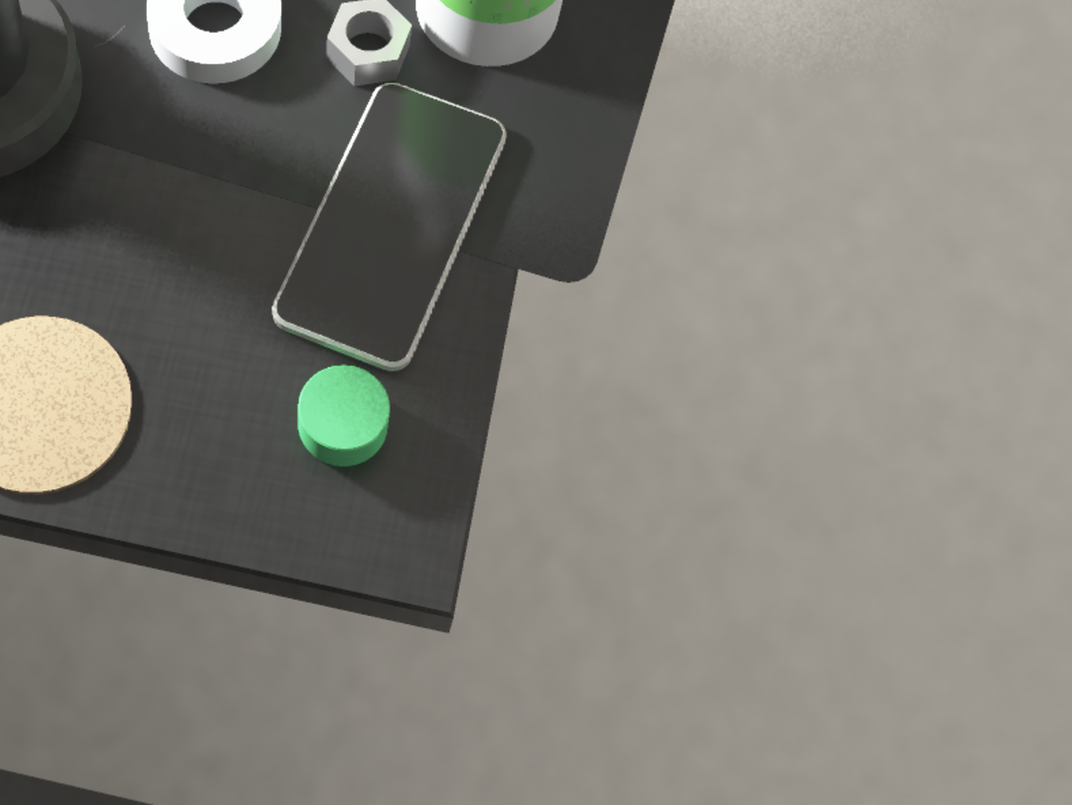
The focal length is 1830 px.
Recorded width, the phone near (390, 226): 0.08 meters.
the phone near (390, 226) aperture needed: 0.08 meters
